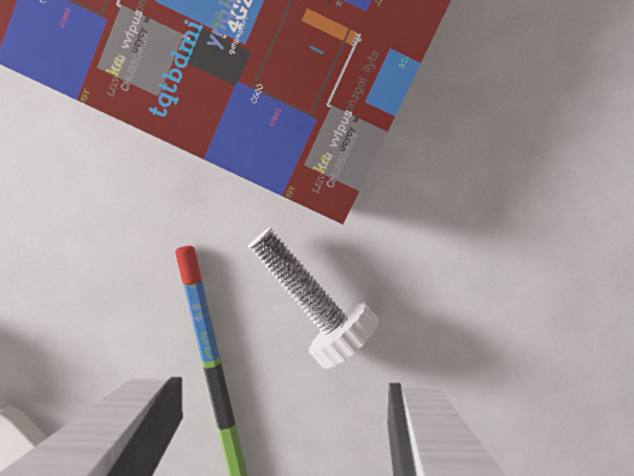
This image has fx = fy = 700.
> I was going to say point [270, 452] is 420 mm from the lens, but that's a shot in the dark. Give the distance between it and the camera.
approx. 303 mm
